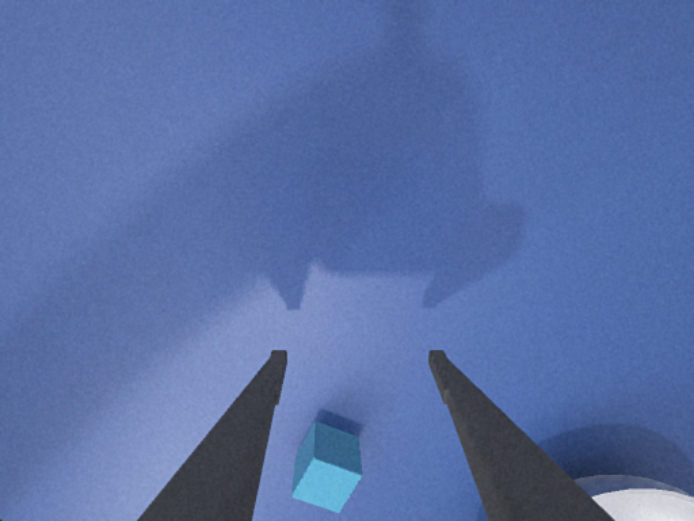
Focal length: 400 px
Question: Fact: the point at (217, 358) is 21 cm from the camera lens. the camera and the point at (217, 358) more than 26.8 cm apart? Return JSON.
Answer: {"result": false}

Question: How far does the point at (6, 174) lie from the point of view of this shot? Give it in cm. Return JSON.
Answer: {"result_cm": 17.8}

